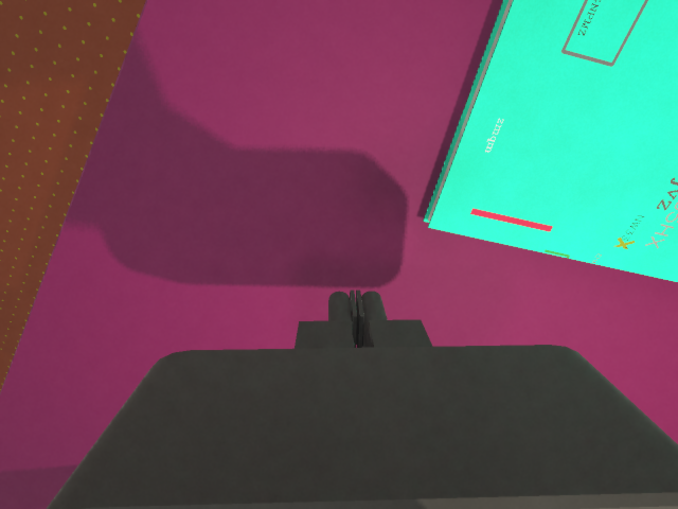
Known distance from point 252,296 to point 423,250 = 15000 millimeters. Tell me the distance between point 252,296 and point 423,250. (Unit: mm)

About 113 millimeters, going by the photo. Is 15000 millimeters a typo?

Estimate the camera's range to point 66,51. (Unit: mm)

Around 641 millimeters.

